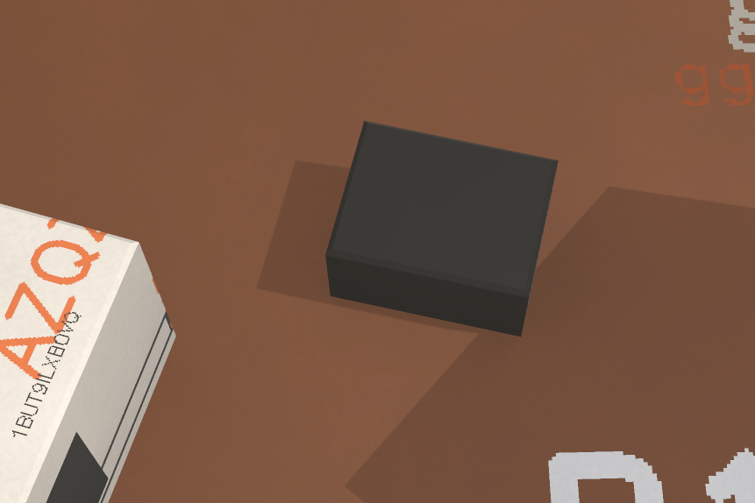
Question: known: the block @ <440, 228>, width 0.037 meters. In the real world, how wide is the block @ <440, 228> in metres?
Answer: It's 0.037 meters.

